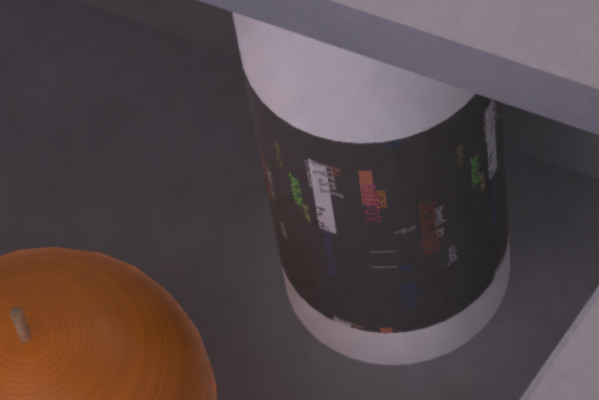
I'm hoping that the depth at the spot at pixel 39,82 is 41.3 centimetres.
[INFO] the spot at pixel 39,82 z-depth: 63.4 centimetres
